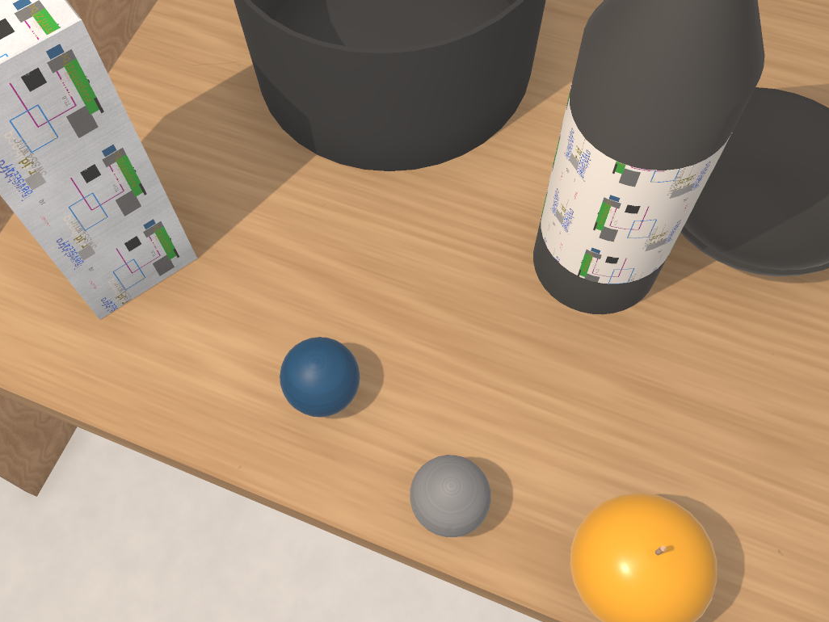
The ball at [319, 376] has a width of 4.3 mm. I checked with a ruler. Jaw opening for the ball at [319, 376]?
It looks closer to 4.3 cm, so I'd double-check that 4.3 mm.

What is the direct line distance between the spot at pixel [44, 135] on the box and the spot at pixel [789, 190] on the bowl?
around 43.9 cm

